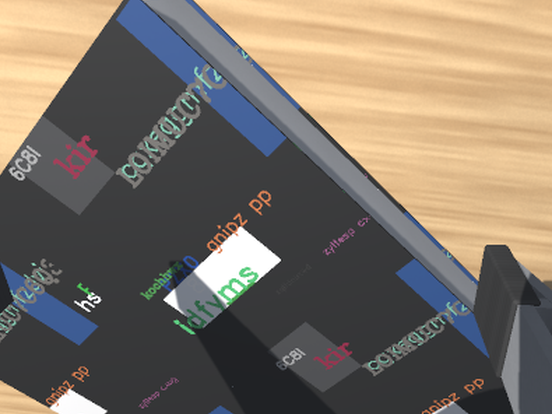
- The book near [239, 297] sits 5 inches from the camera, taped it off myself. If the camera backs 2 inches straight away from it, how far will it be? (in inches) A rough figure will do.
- That would be 7 inches.
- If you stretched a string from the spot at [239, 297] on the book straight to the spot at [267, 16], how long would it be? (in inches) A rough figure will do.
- It comes to 3 inches.
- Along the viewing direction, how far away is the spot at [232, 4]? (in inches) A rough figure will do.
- Depth: 5 inches.
